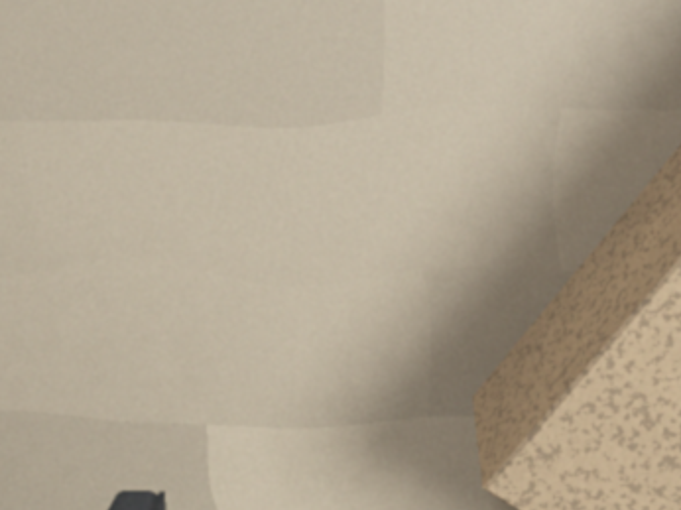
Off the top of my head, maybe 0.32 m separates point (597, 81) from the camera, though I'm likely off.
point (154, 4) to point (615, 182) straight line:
0.111 m
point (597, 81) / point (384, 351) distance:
0.081 m
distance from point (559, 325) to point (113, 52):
0.118 m
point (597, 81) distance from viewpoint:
0.235 m
